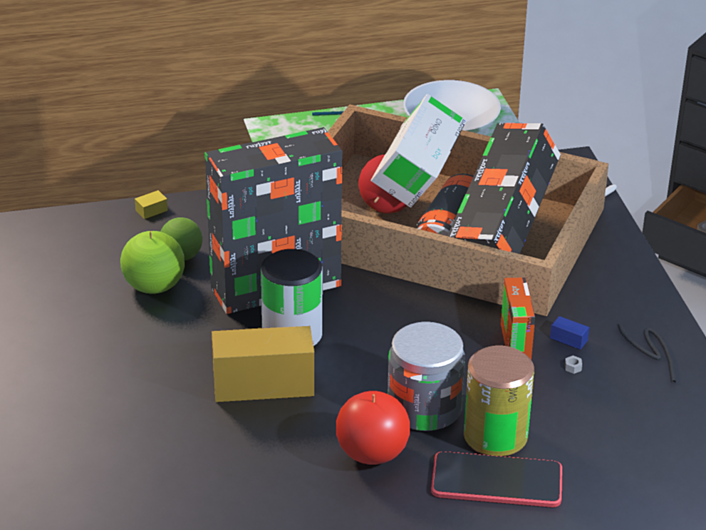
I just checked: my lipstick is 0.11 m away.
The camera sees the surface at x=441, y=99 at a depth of 2.6 m.
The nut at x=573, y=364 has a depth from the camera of 2.11 m.
